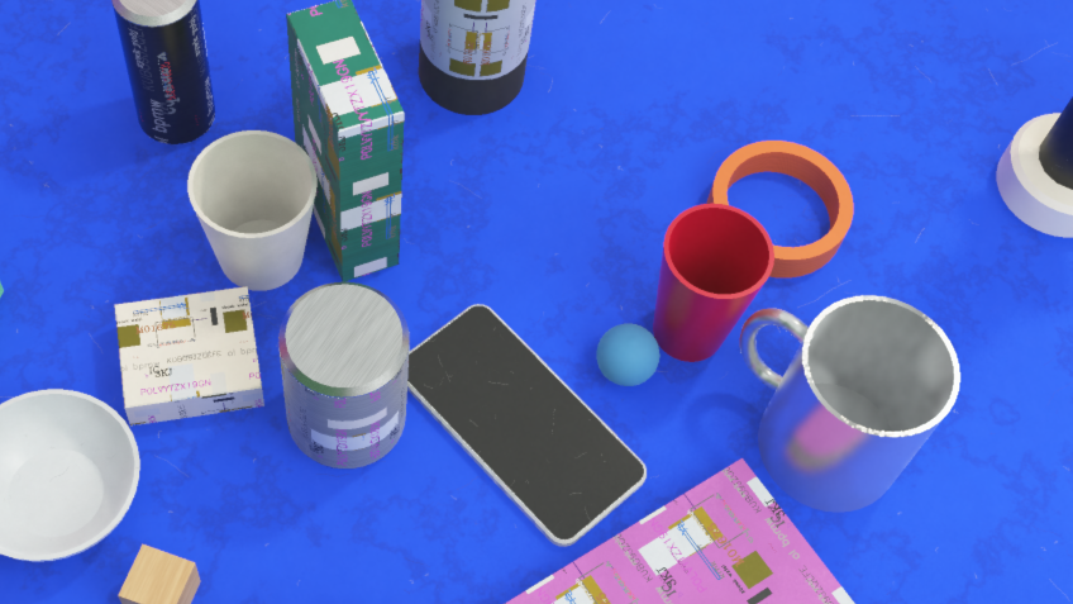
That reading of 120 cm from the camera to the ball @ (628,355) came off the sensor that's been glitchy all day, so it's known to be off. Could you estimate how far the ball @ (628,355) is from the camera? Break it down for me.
Physical size ≈ 3.9 cm
Edges: (596, 355), (658, 355)
Apparent size = 658 - 596 = 62 px
Focal length ≈ 1540 px
Distance from the camera = focal length · physical size / apparent size = 1540 · 3.9 / 62 = 96.9 cm
